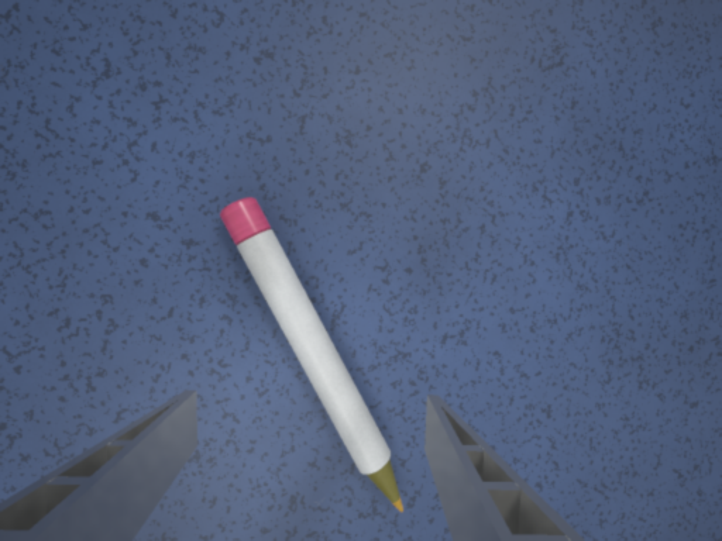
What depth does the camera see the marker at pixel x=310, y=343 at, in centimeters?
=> 14.2 centimeters
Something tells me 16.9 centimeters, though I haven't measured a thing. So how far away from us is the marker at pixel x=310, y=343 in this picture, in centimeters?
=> 14.2 centimeters
